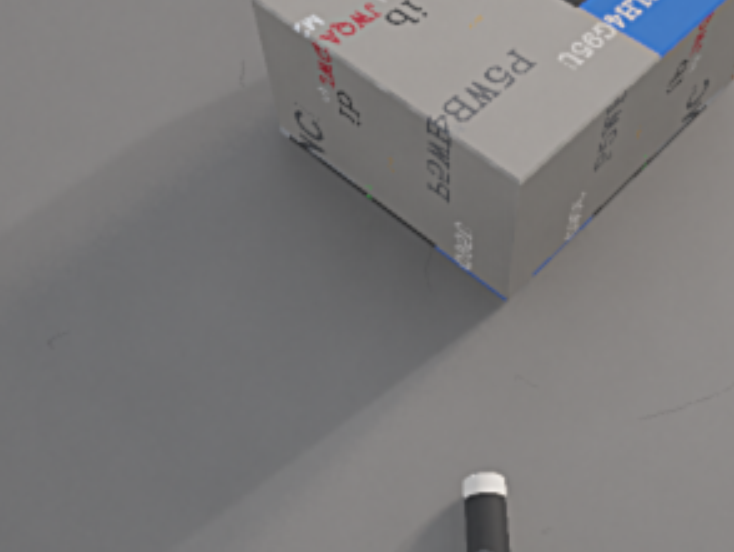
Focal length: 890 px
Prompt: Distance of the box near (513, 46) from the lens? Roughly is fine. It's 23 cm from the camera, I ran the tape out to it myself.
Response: 23 cm

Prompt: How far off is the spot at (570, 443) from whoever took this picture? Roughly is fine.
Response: 22 cm

